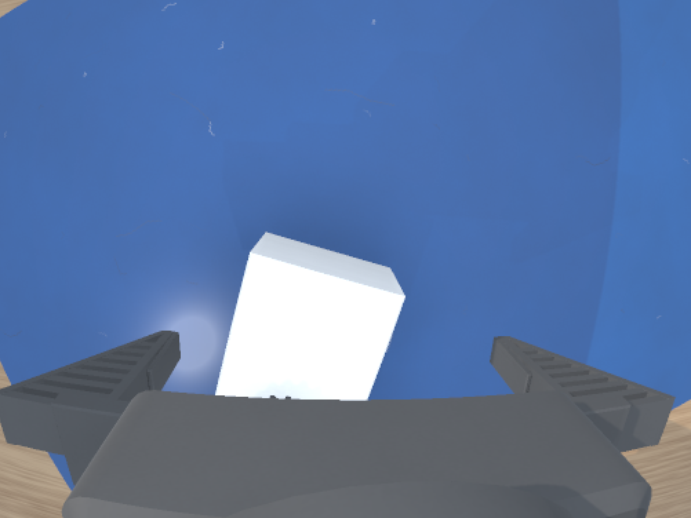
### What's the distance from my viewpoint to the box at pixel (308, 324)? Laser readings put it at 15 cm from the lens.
15 cm, going by the figure you gave.

